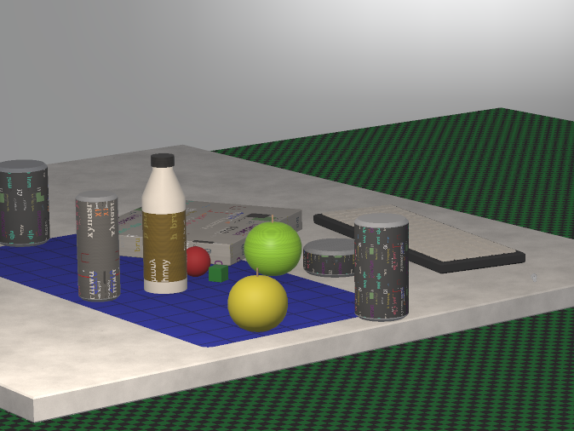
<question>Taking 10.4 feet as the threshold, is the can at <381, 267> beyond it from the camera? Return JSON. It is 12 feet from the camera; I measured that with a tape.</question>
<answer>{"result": true}</answer>
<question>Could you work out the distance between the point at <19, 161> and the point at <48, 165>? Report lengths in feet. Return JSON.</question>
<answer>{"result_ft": 2.2}</answer>
